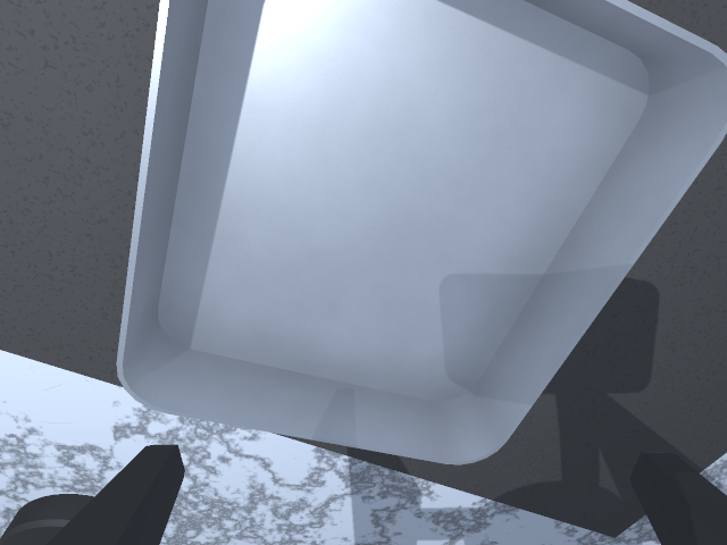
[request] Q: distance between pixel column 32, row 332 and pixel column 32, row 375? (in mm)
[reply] ~33 millimeters
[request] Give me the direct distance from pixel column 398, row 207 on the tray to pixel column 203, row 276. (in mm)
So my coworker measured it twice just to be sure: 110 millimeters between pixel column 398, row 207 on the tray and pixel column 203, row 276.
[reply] 110 millimeters
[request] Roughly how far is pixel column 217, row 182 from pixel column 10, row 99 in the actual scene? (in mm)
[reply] ~91 millimeters
